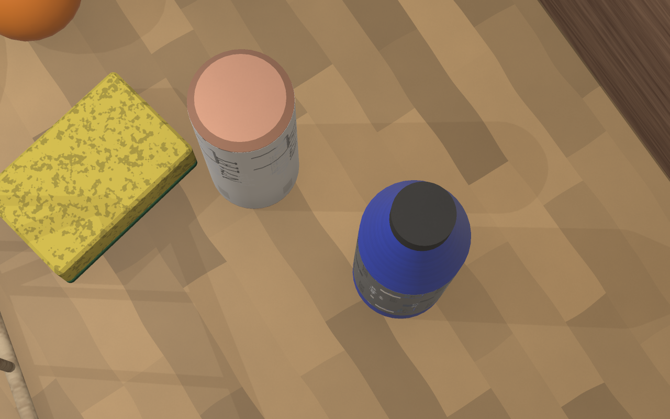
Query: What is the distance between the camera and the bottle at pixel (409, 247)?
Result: 21 inches.
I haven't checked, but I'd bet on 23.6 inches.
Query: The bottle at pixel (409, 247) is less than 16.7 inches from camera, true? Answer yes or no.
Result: No.
